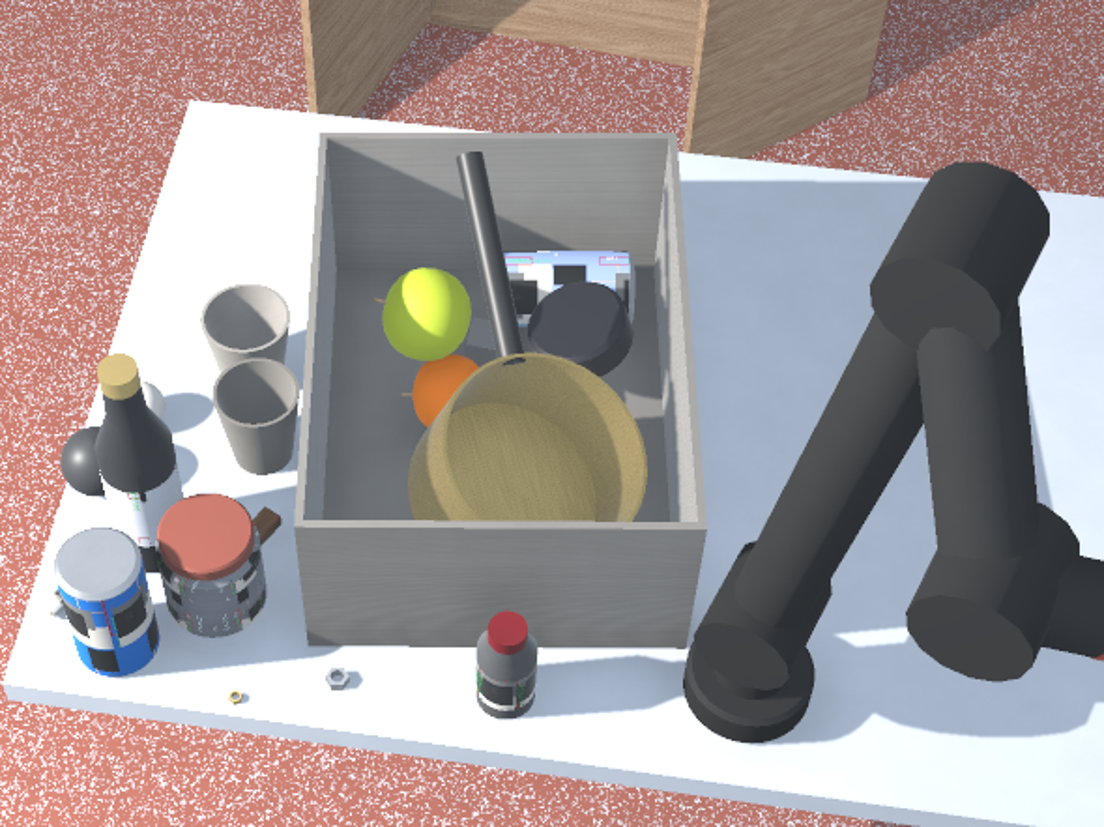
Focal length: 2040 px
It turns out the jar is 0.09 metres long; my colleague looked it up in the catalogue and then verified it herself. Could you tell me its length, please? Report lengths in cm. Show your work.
True span = 9.0 cm, as given
So the length is 9.0 cm.
